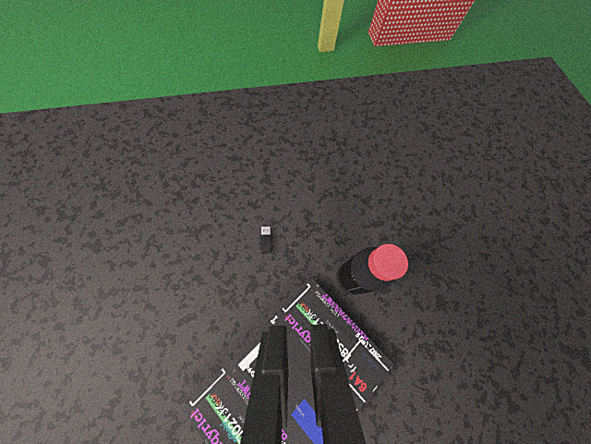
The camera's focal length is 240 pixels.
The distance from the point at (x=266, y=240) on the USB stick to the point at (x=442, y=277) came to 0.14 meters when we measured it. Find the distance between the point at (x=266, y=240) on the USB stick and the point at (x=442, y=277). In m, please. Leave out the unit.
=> 0.14
